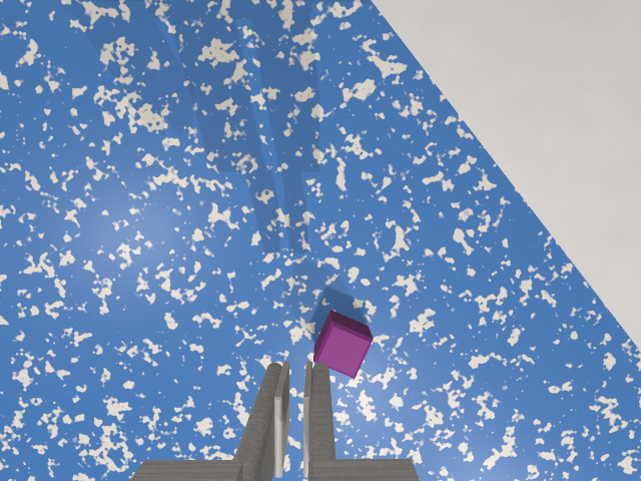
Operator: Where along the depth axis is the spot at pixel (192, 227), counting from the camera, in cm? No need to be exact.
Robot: 17 cm
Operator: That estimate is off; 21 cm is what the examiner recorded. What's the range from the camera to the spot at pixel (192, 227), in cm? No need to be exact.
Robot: 21 cm
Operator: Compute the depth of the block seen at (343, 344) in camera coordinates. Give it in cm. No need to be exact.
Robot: 19 cm
